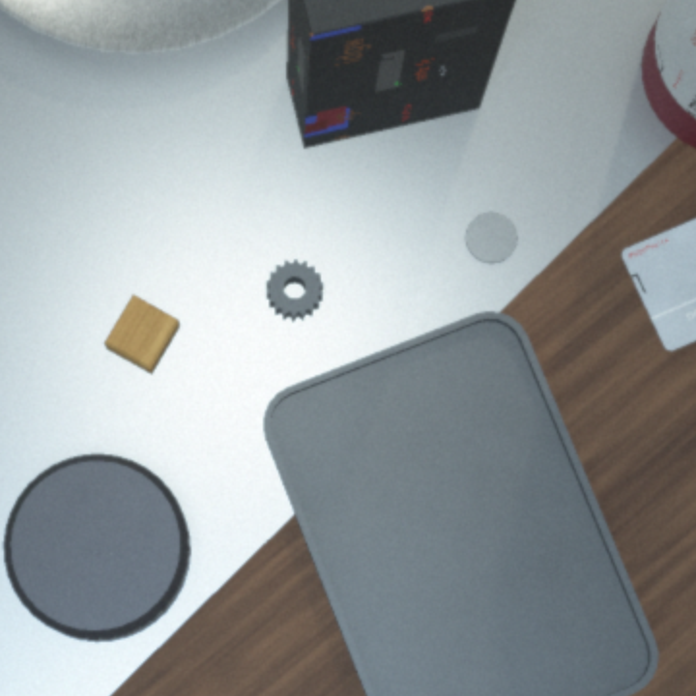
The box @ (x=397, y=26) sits 933 mm from the camera.
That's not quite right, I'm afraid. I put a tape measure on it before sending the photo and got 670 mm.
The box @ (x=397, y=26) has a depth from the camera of 670 mm.
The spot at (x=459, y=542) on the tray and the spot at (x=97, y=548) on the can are 122 mm apart.
